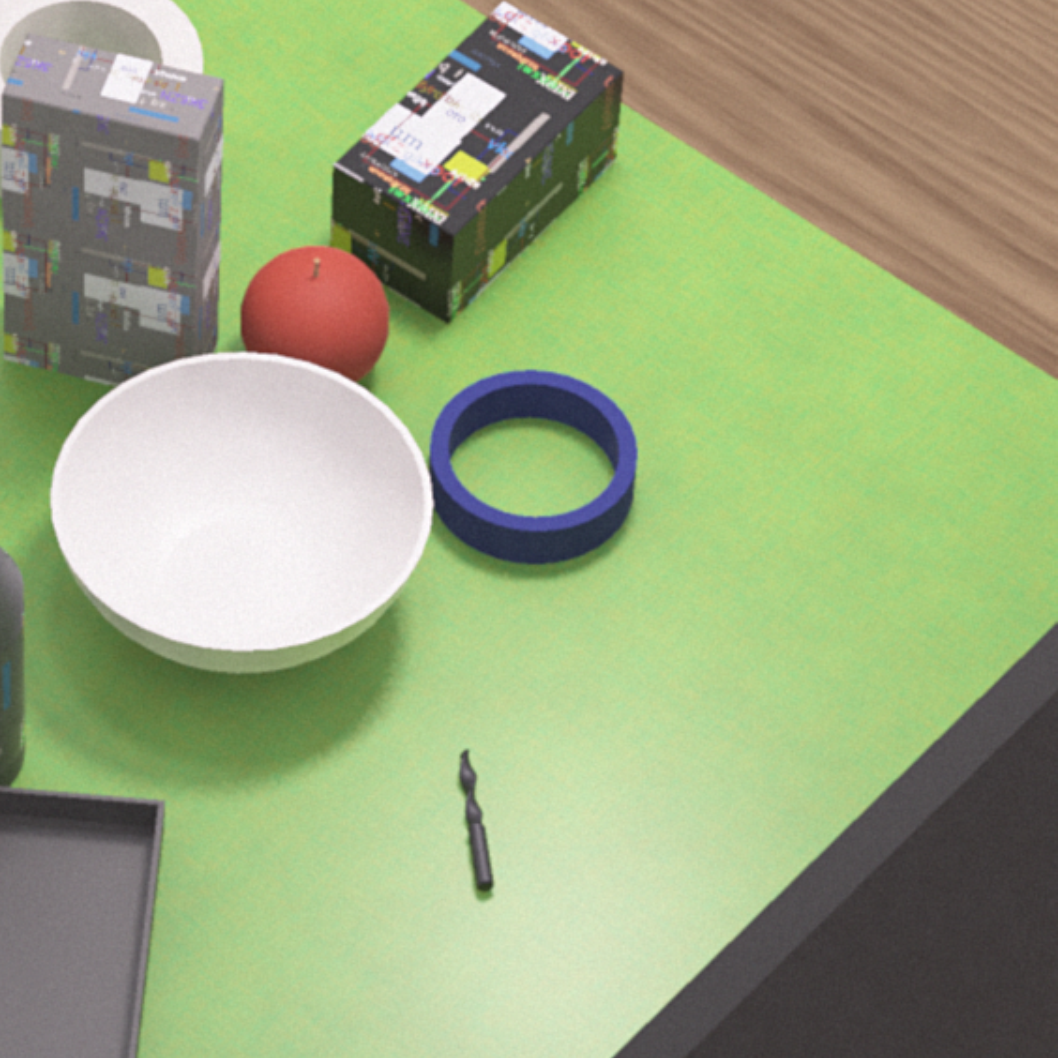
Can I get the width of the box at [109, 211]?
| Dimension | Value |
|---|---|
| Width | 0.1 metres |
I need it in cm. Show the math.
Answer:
True size = 10.0 cm (given)
No estimate is needed, so the answer is 10.0 cm.
